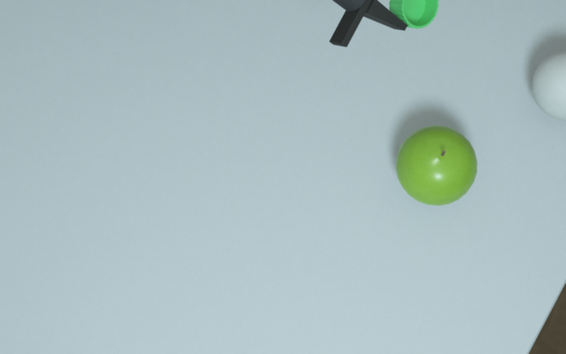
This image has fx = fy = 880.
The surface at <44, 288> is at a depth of 821 mm.
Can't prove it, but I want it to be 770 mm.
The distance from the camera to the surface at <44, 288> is 821 mm.
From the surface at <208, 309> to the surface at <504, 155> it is 320 mm.
